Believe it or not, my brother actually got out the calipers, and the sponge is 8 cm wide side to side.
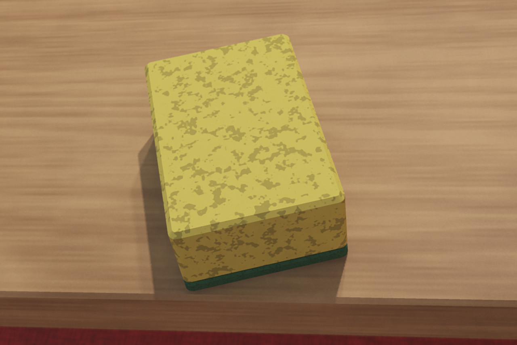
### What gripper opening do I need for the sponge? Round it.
8 cm.

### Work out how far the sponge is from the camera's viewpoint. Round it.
Approx. 37 cm.

